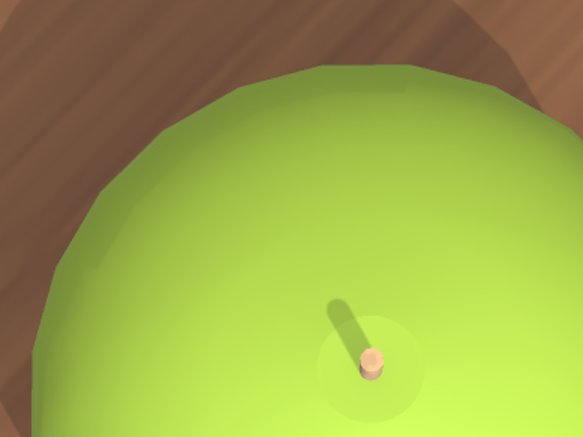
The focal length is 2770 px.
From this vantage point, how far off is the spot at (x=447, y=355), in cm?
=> 30.2
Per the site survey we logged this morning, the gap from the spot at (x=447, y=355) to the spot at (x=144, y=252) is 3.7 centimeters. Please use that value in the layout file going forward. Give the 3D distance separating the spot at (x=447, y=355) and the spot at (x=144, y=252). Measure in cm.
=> 3.7
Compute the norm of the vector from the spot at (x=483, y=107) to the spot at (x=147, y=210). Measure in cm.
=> 4
